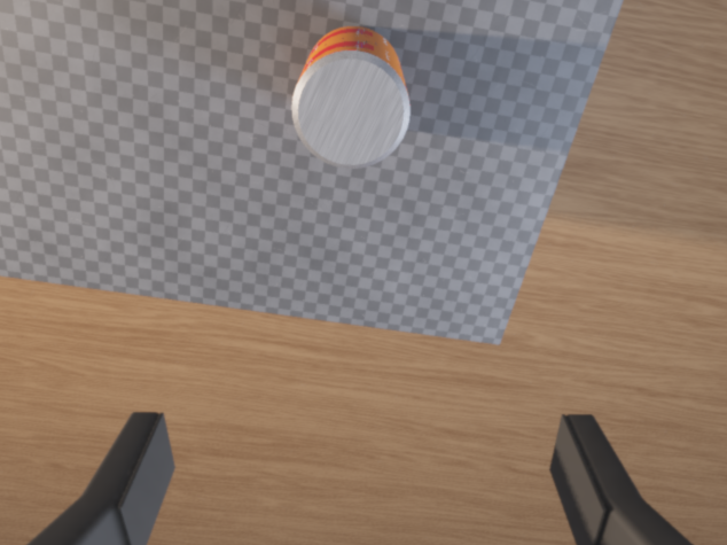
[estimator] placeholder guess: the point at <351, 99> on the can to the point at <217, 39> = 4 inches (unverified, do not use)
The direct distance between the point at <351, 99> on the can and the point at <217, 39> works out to 6 inches.
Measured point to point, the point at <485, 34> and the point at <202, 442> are 71 inches apart.
